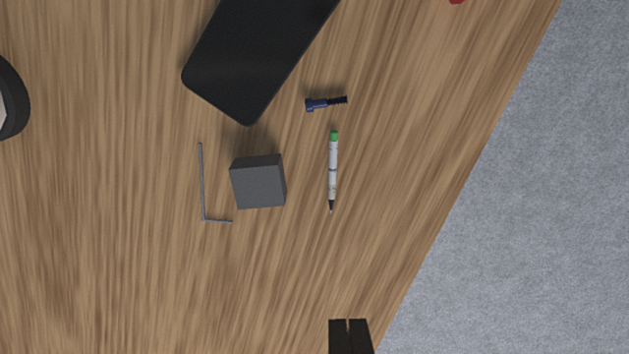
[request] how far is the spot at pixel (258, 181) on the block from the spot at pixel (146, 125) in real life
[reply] Estimated: 11.6 cm.
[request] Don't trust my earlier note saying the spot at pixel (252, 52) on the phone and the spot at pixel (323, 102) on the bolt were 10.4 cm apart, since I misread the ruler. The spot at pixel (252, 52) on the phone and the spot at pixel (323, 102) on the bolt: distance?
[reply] They're about 7.1 cm apart.
